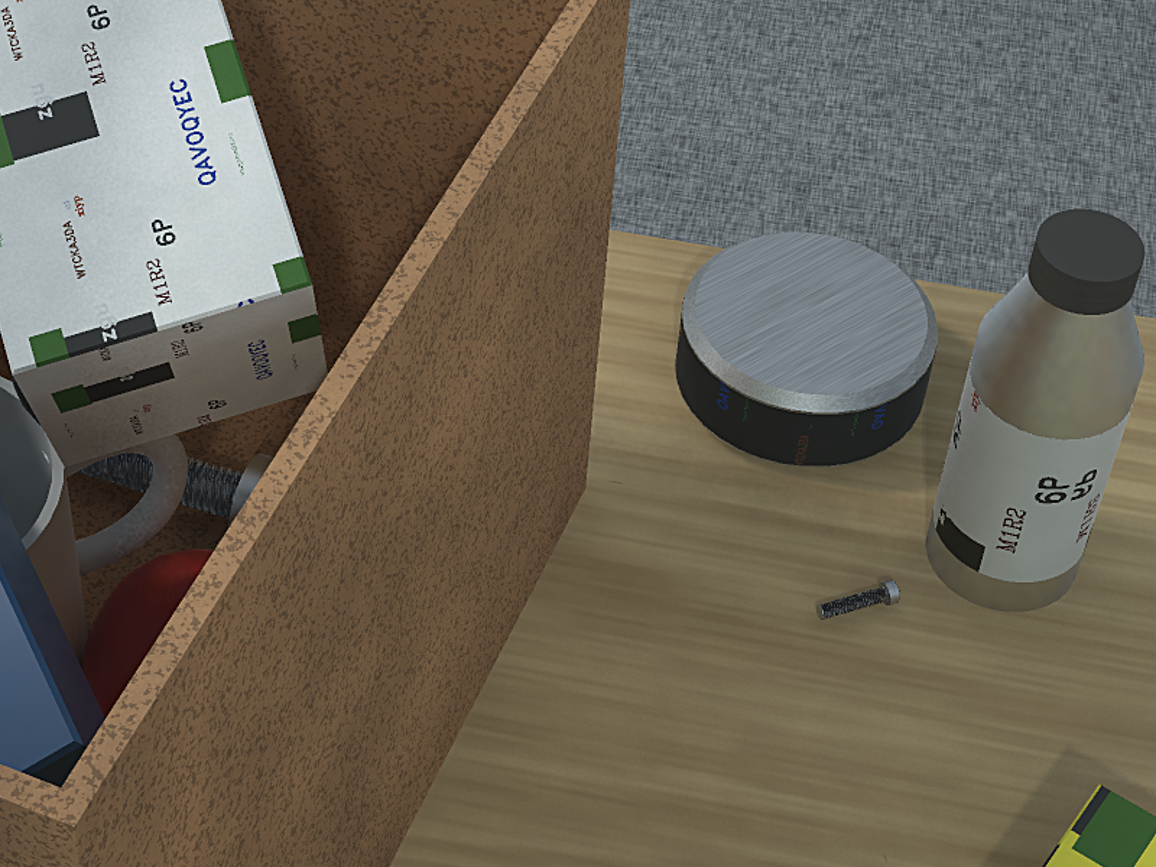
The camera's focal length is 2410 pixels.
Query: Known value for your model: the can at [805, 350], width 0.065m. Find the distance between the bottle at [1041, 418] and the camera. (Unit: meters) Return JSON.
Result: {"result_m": 0.55}
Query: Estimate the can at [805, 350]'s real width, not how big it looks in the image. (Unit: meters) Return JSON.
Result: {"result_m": 0.065}
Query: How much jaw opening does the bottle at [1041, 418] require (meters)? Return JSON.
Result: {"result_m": 0.038}
